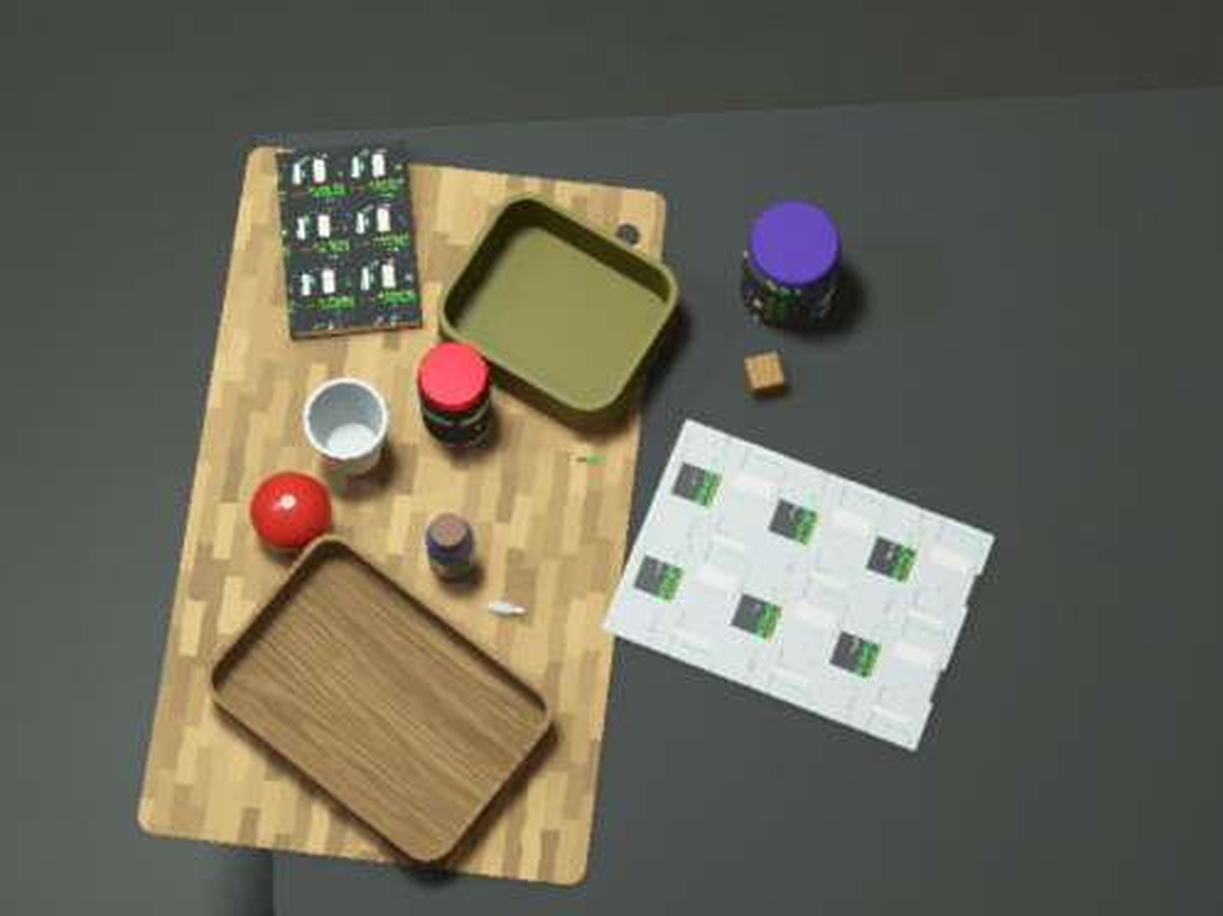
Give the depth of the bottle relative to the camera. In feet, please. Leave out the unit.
9.1

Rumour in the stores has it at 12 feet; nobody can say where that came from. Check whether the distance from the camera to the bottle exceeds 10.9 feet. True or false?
False

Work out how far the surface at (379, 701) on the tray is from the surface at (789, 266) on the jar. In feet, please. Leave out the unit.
1.7

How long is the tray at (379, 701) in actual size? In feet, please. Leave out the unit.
0.9

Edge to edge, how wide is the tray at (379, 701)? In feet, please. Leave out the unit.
0.6

